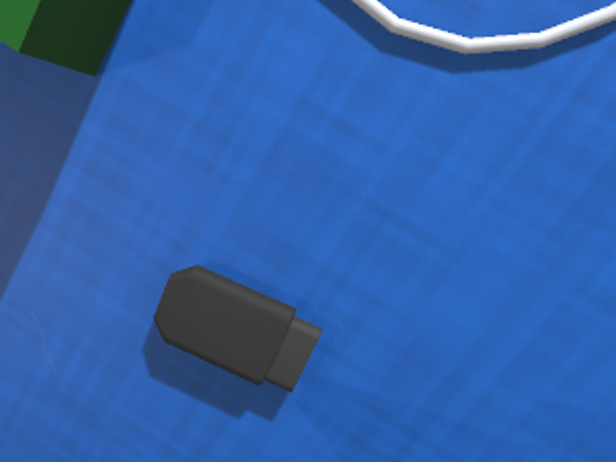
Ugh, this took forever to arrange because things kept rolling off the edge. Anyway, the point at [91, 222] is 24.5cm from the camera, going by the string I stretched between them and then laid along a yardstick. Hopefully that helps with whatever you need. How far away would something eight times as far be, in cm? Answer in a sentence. It works out to 196cm.
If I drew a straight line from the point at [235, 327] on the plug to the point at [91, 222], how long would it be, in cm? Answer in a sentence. I get 7.2cm.
